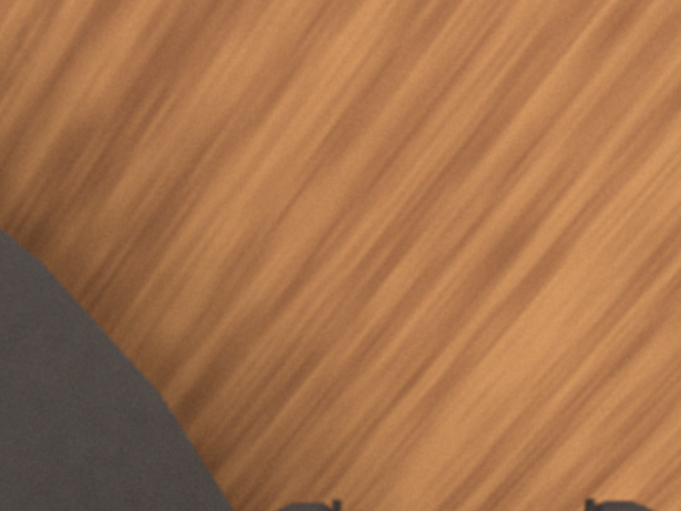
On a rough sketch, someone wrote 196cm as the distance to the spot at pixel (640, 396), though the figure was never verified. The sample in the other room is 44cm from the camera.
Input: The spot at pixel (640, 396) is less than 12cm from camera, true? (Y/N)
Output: N
